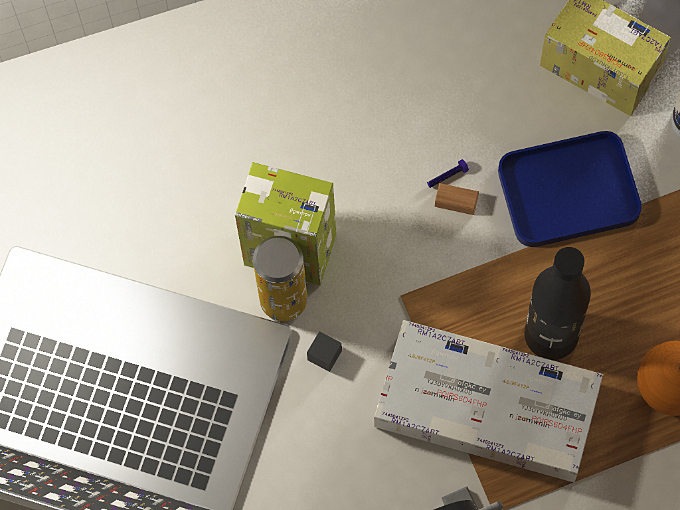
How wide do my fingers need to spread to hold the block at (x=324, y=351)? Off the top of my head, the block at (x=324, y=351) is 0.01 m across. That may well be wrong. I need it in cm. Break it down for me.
Depth ≈ 222.5 cm
Opposite edges: (311, 344), (336, 358)
Apparent span = √((336 - 311)² + (358 - 344)²) = 29 px
Focal length ≈ 2050 px
Actual span = depth · apparent span / focal length = 222.5 · 29 / 2050 = 3.1 cm
